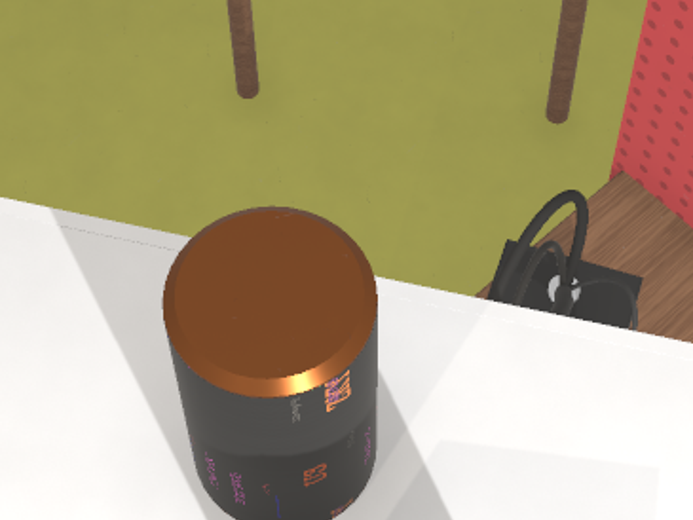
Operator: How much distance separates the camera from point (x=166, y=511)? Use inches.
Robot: Depth: 26 inches.
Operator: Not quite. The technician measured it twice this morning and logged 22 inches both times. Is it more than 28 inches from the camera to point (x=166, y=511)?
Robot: no
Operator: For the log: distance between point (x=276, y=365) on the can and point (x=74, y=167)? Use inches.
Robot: Straight line: 57 inches.
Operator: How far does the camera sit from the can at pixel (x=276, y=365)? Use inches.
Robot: Depth: 18 inches.
